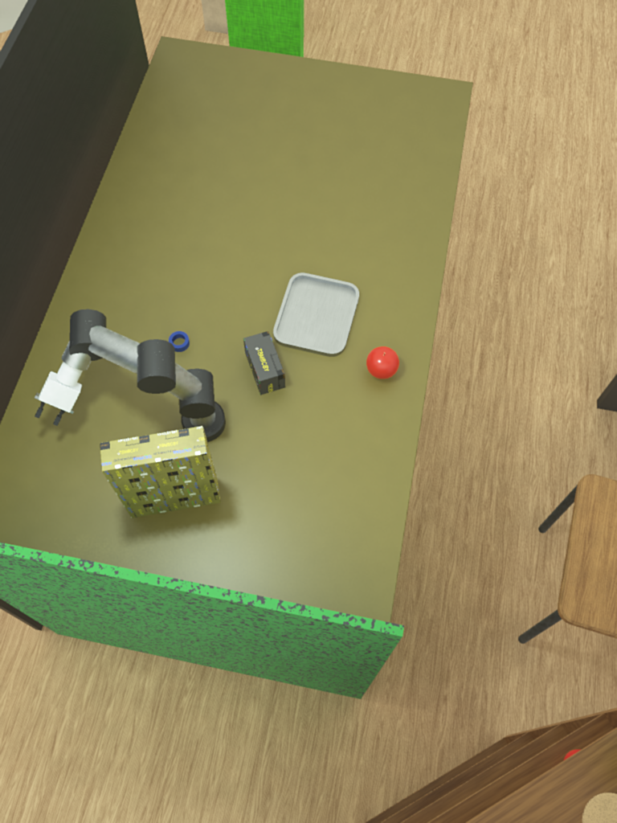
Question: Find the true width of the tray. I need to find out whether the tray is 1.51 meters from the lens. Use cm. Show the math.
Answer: Distance ≈ 192.7 cm
Edges: (281, 305), (351, 323)
Span in the image = sqrt((351 - 281)^2 + (323 - 305)^2) = 72 px
Focal length ≈ 770 px
True span = distance * span in the image / focal length = 192.7 * 72 / 770 = 18.0 cm
